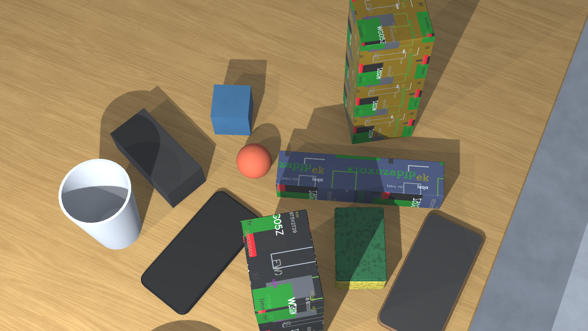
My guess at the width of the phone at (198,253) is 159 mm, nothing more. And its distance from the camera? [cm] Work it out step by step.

Actual size ≈ 7.0 cm
Edge pixels: (179, 233), (223, 270)
Size in pixels = √((223 − 179)² + (270 − 233)²) = 57 px
Focal length ≈ 760 px
Distance from the camera = focal length × actual size / size in pixels = 760 × 7.0 / 57 = 93.3 cm
